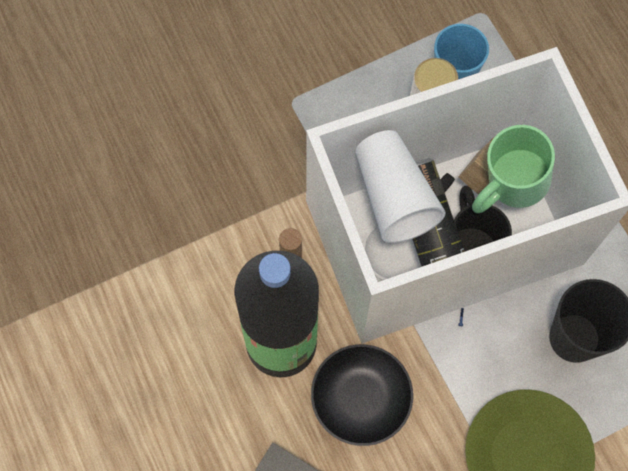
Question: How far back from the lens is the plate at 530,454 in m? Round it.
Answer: 1.3 meters

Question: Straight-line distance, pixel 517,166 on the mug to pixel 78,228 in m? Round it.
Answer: 1.3 meters

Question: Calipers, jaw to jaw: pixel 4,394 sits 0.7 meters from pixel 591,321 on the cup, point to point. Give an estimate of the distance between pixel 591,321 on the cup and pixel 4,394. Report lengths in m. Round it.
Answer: 0.7 meters

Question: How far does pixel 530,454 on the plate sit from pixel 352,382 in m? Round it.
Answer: 0.2 meters

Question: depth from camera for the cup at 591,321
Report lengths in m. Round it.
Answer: 1.3 meters

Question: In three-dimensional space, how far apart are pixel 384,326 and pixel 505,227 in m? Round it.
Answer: 0.2 meters

